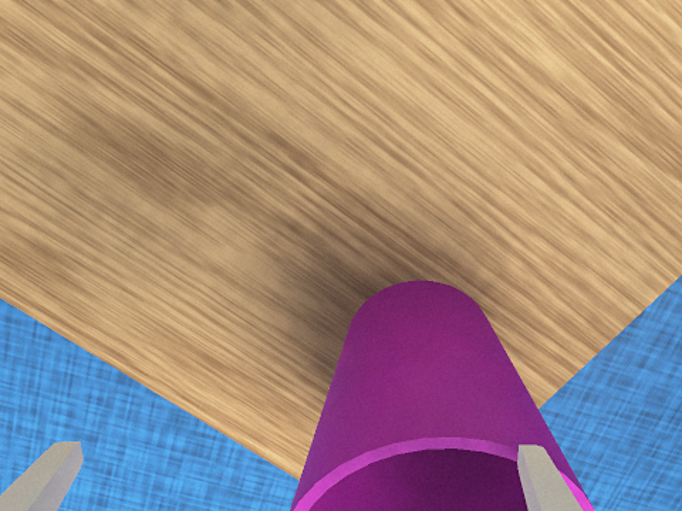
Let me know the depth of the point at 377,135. 22.3 centimeters.
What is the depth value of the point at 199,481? 28.5 centimeters.
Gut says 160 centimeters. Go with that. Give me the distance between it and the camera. 28.5 centimeters.
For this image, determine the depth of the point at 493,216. 23.1 centimeters.
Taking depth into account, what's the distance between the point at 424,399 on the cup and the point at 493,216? 8.9 centimeters.
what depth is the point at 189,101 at 22.1 centimeters.
